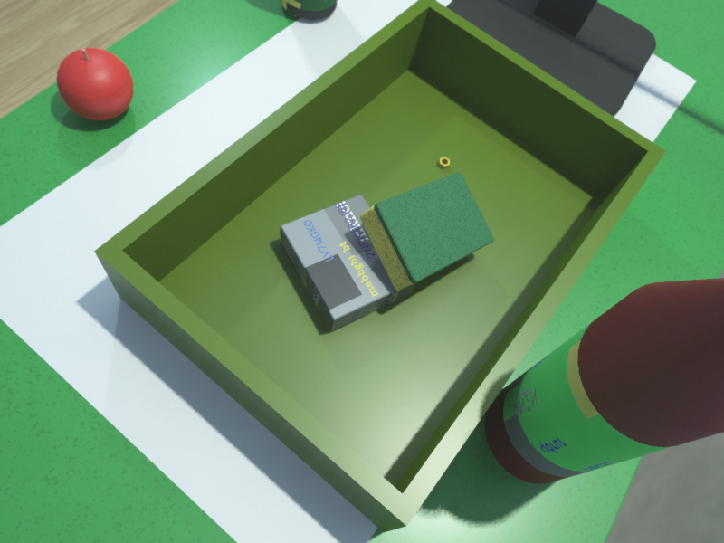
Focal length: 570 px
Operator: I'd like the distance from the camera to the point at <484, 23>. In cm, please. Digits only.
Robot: 63.2
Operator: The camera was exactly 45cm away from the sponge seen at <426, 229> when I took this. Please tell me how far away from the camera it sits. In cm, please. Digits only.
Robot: 45
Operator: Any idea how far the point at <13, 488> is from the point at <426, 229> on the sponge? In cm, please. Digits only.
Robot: 34.2
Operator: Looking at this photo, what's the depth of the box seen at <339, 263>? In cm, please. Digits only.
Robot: 46
